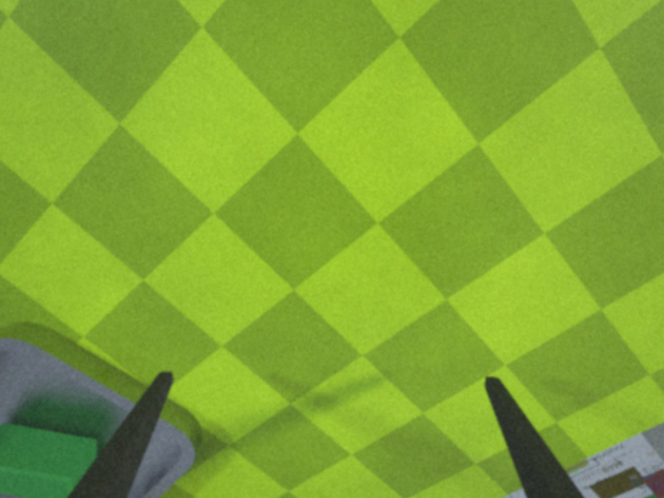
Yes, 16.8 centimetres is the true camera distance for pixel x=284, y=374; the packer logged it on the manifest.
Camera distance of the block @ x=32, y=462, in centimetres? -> 16.4 centimetres
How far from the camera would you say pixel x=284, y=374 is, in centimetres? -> 16.8 centimetres
